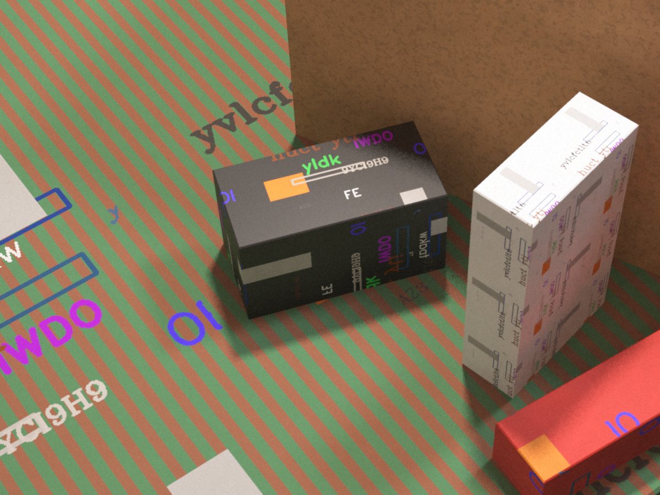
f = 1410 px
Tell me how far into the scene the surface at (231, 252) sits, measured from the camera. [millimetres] 855 mm
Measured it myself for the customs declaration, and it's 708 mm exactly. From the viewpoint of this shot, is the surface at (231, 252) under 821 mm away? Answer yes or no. yes
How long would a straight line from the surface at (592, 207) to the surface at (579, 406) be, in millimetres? 91 mm
